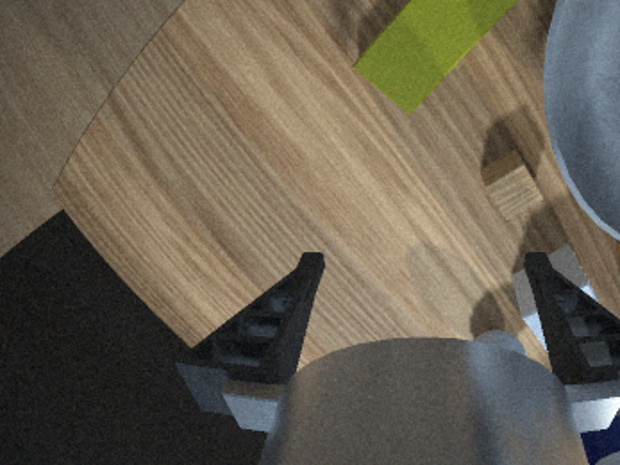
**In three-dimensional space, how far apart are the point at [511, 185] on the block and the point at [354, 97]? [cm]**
9

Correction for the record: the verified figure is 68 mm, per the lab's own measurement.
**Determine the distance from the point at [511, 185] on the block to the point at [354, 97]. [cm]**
6.8

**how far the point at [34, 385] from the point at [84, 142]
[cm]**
16.9

